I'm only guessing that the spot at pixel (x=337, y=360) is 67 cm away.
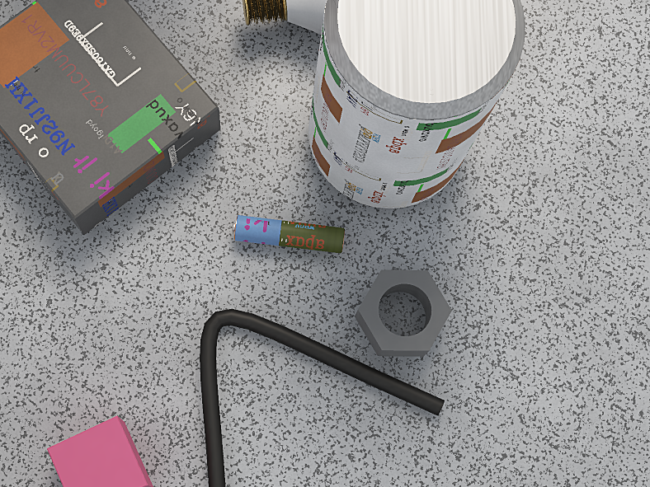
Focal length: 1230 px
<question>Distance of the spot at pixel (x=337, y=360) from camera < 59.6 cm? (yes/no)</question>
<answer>yes</answer>
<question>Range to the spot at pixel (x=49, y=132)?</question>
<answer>47.9 cm</answer>
